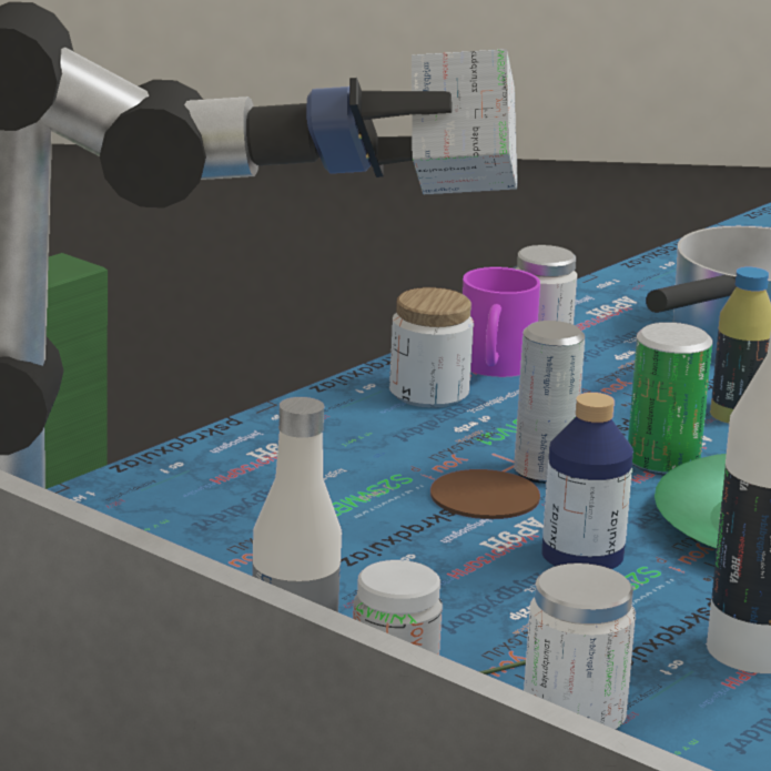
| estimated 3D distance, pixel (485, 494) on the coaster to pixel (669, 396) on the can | 0.6 ft |
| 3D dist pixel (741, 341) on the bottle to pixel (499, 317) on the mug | 0.8 ft |
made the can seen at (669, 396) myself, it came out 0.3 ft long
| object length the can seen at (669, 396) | 0.3 ft |
